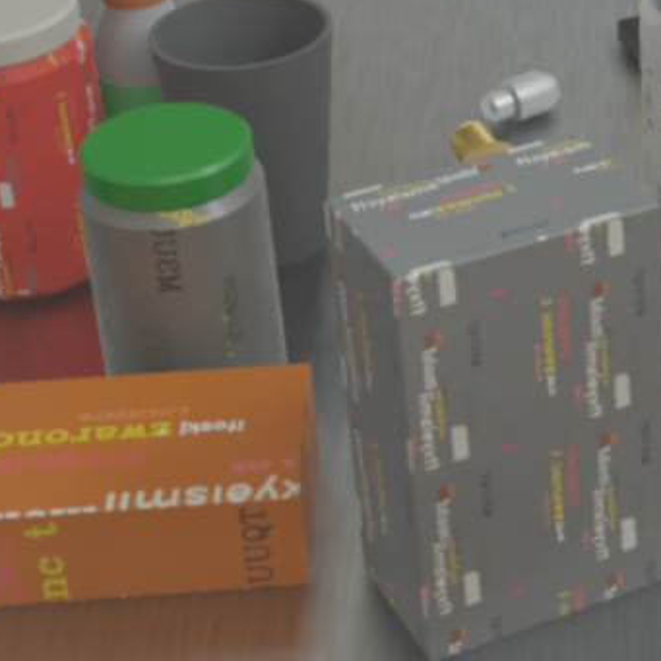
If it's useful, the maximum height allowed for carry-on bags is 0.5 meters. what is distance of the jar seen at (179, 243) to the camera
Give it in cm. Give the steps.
True span ≈ 10.7 cm
Edge pixels: (161, 105), (193, 369)
Apparent span = sqrt((193 - 161)^2 + (369 - 105)^2) = 266 px
Focal length ≈ 2450 px
Depth = focal length * true span / apparent span = 2450 * 10.7 / 266 = 98.6 cm
